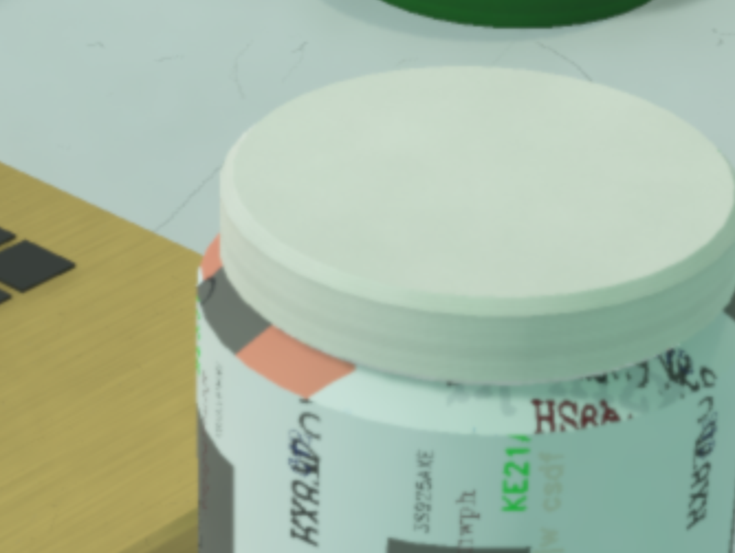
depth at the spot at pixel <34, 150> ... 71.3 cm.
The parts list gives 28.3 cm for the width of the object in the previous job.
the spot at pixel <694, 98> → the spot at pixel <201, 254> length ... 16.4 cm.
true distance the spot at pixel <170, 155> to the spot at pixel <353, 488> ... 28.5 cm.
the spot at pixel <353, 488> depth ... 43.8 cm.
